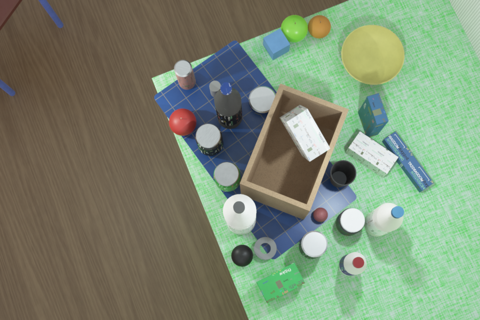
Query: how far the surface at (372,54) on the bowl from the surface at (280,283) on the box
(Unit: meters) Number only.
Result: 0.76
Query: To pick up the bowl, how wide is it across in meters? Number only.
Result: 0.19
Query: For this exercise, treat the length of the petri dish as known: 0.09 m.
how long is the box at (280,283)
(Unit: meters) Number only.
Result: 0.12
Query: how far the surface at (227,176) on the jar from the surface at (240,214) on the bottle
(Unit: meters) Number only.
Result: 0.24
